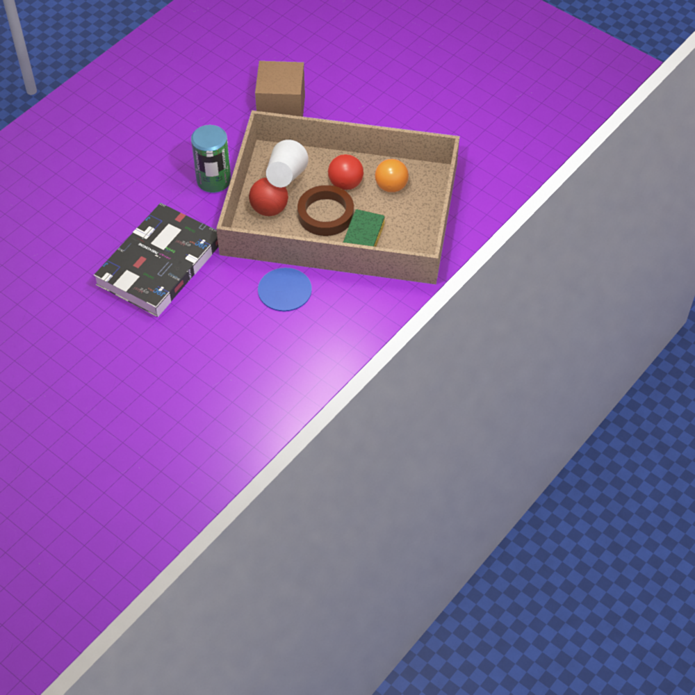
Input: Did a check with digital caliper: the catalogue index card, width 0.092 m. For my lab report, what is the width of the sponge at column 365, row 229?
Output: 0.06 m
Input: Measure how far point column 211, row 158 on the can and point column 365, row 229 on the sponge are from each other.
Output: 0.31 m
